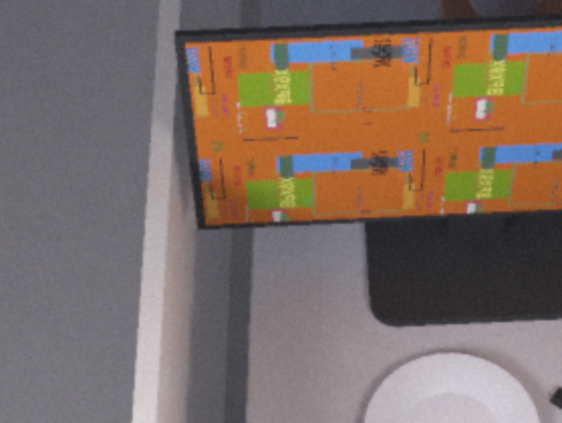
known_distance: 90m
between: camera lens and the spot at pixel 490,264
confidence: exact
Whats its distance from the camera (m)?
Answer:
That 90m doesn't fit this picture. I'd estimate 2.22m.
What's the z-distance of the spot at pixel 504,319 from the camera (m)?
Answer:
2.2m.
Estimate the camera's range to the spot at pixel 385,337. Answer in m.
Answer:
2.2m.
